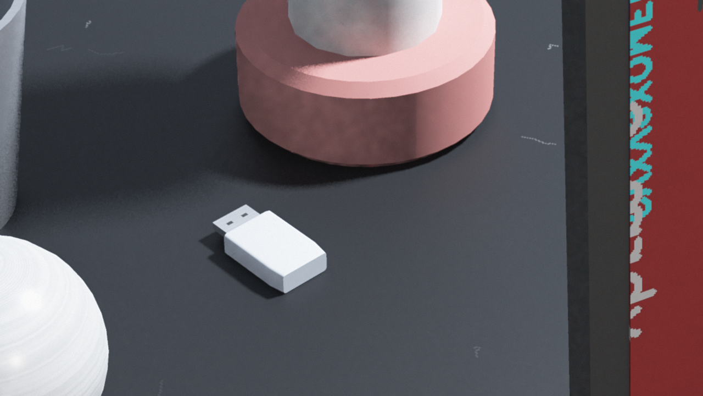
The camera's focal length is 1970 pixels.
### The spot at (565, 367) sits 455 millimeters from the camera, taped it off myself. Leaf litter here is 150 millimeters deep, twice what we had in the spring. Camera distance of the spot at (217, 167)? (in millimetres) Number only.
518

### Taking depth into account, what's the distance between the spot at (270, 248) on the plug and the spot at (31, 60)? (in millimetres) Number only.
117

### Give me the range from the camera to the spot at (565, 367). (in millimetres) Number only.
455

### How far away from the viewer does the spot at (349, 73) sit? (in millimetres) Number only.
504

